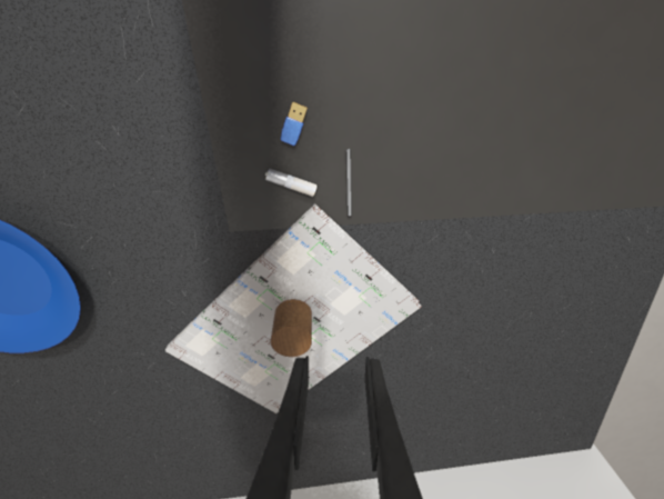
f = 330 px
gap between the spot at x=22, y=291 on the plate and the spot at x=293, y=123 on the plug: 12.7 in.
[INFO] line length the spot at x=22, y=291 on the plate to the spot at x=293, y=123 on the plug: 12.7 in
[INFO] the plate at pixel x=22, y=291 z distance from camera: 13.2 in
